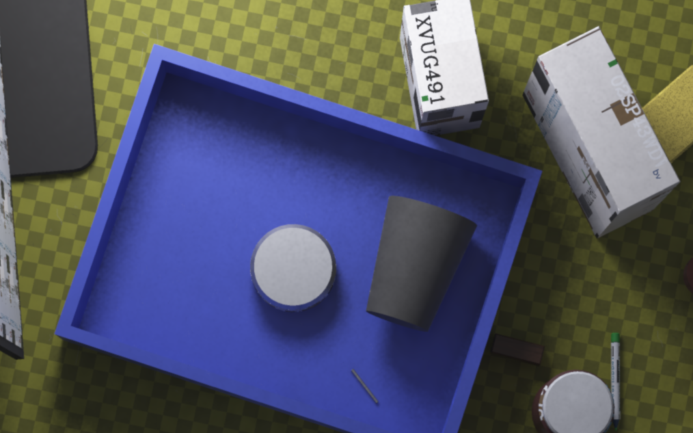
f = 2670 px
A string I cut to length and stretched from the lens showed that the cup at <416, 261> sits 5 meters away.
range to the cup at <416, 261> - 5 meters
